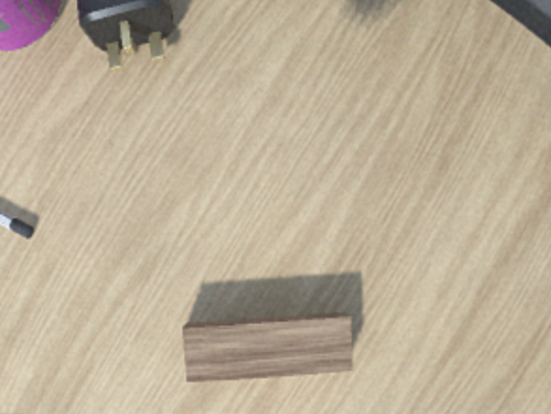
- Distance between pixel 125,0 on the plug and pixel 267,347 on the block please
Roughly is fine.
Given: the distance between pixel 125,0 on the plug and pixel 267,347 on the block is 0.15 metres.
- 0.15 metres
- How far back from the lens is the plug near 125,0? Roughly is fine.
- 0.18 metres
